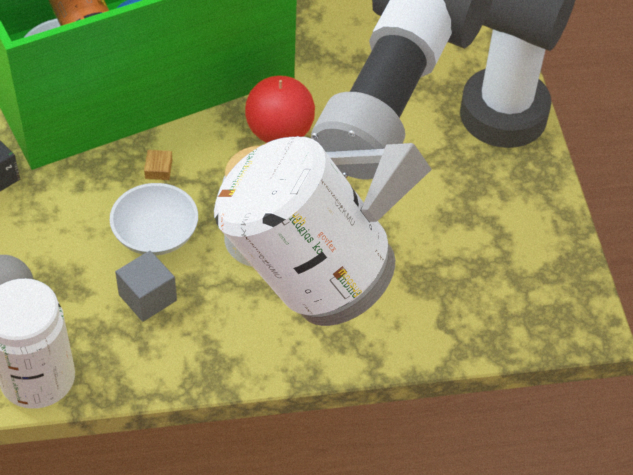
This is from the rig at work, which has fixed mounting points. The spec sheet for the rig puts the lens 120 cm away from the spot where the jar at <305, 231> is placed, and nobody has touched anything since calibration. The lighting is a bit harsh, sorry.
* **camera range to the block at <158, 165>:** 185.7 cm
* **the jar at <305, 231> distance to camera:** 120 cm
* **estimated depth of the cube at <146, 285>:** 168.9 cm
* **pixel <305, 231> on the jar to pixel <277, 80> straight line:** 70.2 cm
